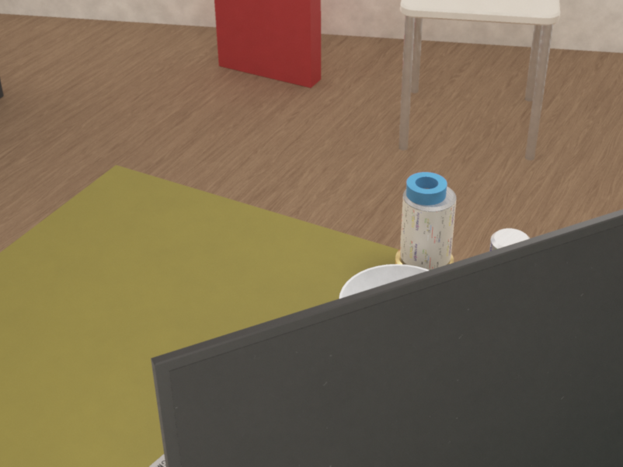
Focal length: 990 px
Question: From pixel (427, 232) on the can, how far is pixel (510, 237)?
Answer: Around 120 mm, point to point.

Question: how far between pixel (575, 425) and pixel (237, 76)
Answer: About 2691 mm apart.

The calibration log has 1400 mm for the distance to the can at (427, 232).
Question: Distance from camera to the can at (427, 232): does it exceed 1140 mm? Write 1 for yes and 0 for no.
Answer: 1

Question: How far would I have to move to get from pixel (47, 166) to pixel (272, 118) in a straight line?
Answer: Straight line: 734 mm.

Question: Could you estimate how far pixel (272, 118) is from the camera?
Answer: Depth: 3242 mm.

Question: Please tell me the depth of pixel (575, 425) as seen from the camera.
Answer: That's 910 mm.

